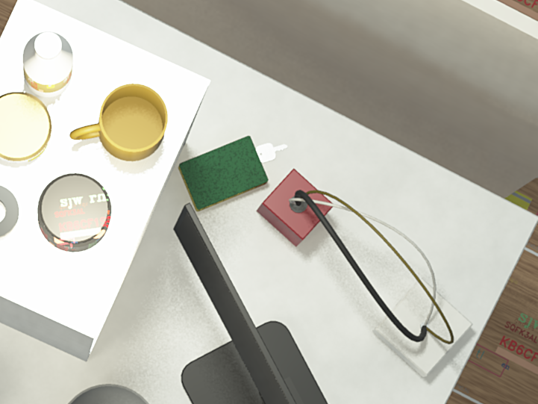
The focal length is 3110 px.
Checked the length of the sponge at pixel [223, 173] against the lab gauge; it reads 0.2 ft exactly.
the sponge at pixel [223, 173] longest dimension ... 0.2 ft
